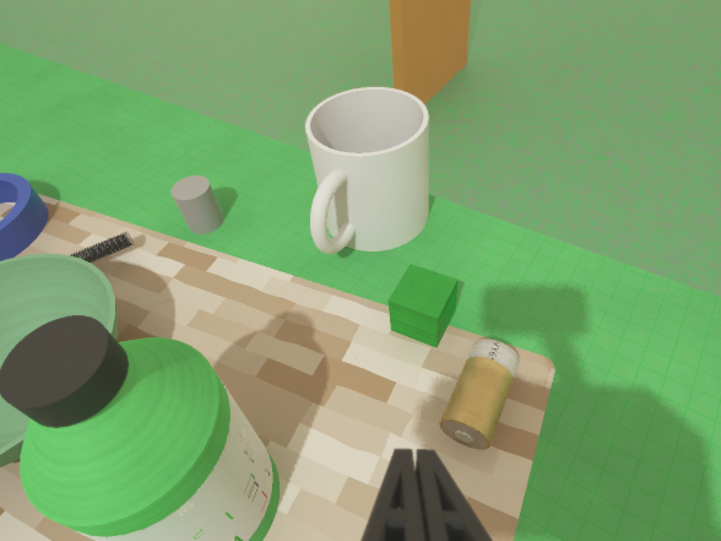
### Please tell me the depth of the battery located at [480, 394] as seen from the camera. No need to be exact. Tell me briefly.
Roughly 9 inches.

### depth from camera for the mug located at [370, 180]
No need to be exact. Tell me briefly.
Roughly 12 inches from the viewpoint.

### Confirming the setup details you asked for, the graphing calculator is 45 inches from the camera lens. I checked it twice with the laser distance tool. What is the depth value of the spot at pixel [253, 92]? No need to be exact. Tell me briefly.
Depth: 74 inches.

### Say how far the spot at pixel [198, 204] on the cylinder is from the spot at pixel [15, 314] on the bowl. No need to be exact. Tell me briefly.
5 inches or so.

